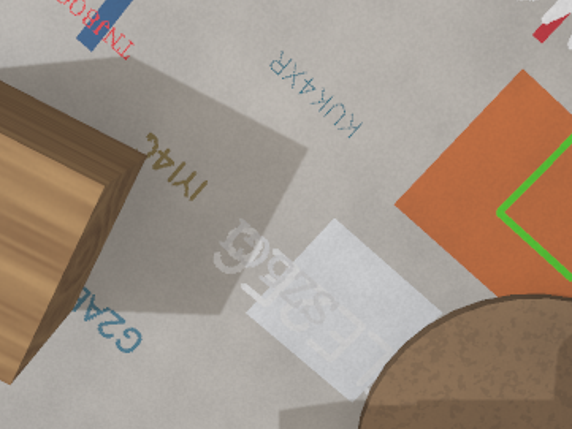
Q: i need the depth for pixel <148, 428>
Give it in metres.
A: About 0.197 m.
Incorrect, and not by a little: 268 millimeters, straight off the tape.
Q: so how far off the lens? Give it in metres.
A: 0.268 m.
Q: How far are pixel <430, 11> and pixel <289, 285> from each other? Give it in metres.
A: About 0.102 m.
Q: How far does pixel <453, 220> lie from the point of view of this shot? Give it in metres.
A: About 0.253 m.
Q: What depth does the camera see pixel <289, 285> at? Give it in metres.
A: About 0.257 m.
